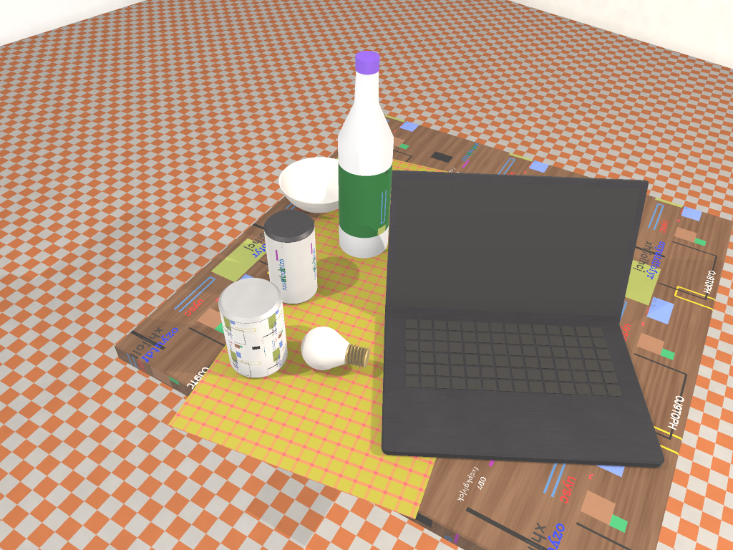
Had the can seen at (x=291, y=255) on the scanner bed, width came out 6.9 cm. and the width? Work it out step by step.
Physical size ≈ 6.9 cm (from the question)
Answer: 6.9 cm
